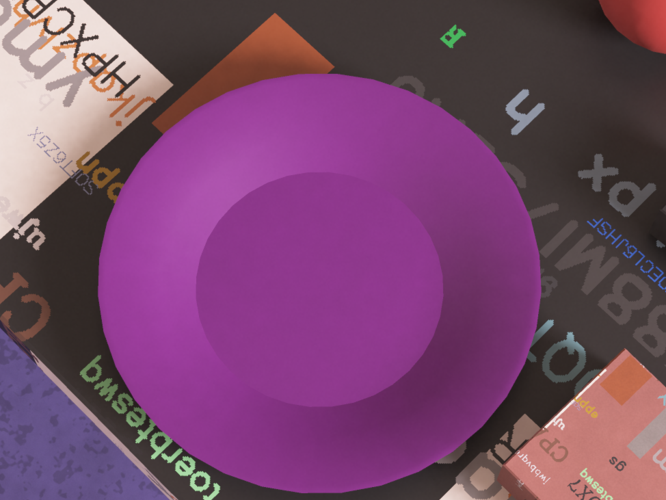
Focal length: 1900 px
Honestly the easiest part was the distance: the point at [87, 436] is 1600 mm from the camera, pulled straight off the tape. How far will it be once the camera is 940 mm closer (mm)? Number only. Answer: 660
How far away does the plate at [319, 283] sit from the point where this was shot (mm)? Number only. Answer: 868
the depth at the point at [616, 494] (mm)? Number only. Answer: 809
